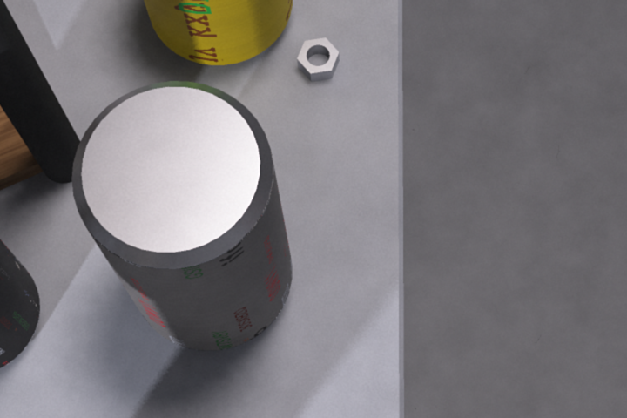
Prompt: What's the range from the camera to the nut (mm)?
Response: Approx. 559 mm.

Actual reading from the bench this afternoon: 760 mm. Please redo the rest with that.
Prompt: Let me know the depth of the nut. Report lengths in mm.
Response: 760 mm.

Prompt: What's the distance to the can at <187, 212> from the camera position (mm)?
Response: Approx. 555 mm.

